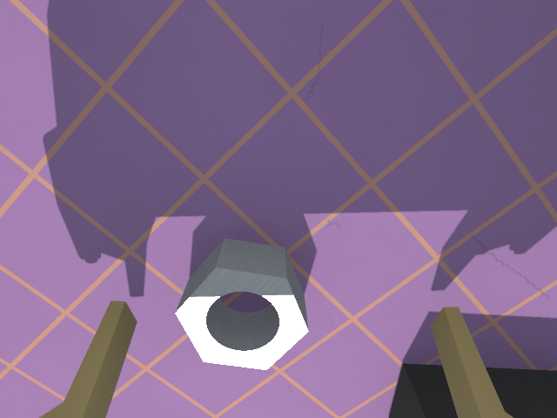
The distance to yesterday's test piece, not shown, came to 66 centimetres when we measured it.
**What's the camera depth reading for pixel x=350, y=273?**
The distance from the camera to pixel x=350, y=273 is 13.5 centimetres.

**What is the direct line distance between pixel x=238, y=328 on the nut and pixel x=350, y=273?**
Pixel x=238, y=328 on the nut and pixel x=350, y=273 are 4.6 centimetres apart.

